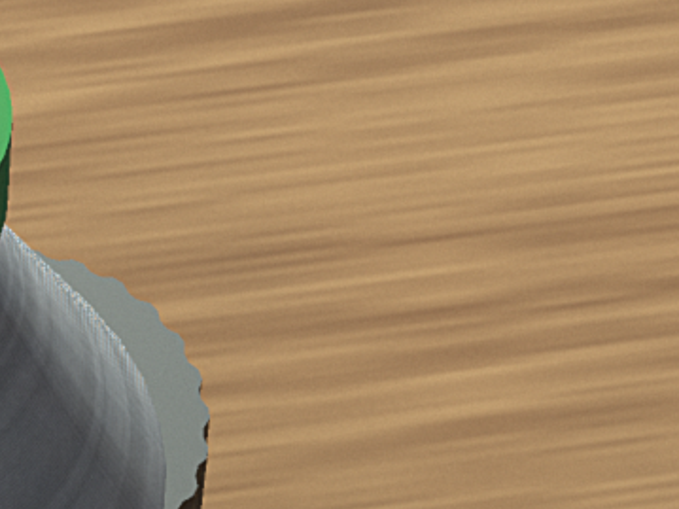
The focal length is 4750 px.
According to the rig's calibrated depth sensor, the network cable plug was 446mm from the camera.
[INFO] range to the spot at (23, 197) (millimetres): 695
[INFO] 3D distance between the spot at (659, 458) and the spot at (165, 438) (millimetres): 78
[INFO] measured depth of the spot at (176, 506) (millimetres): 634
